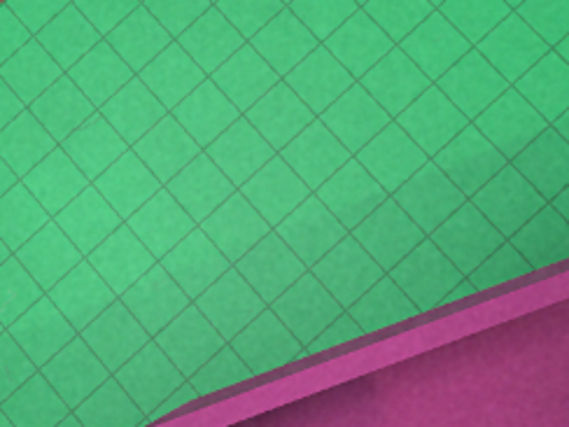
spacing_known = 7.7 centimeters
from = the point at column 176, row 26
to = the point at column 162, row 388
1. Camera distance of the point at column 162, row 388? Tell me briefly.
16.9 centimeters.
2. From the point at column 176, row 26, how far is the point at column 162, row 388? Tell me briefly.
It comes to 7.7 centimeters.
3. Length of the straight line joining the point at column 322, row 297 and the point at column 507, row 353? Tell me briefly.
3.8 centimeters
